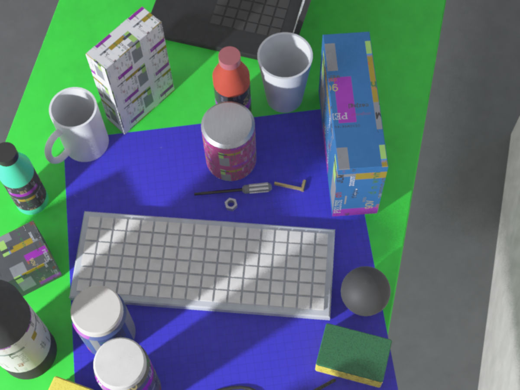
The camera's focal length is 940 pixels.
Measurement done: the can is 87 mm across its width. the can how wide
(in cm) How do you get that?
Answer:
True span = 8.7 cm (your figure)
No estimate is needed, so the answer is 8.7 cm.
